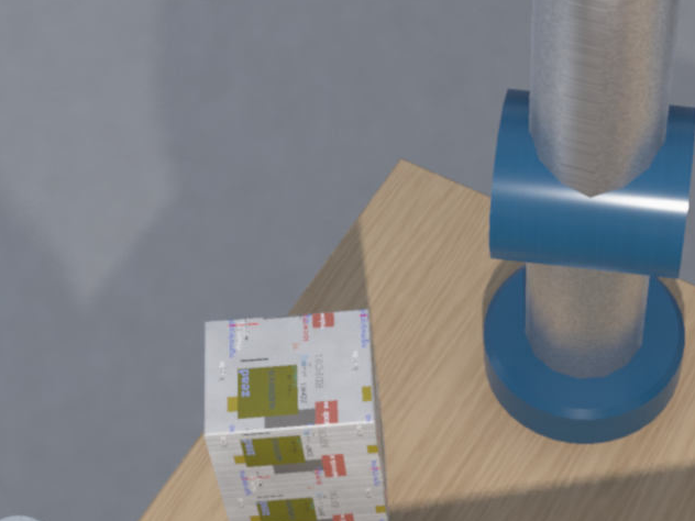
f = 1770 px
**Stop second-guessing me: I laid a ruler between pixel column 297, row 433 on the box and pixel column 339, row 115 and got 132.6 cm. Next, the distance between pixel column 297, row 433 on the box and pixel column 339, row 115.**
132.6 cm

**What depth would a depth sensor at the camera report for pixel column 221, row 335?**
around 98.2 cm

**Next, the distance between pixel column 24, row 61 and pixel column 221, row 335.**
around 143.2 cm

